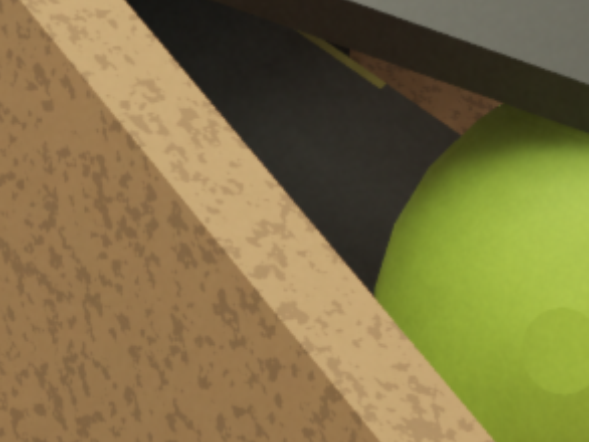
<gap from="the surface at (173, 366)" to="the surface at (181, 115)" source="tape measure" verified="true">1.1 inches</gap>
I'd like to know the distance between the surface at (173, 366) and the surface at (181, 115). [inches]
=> 1.1 inches
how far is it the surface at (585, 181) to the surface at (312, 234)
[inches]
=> 3.5 inches
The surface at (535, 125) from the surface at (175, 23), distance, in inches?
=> 4.1 inches
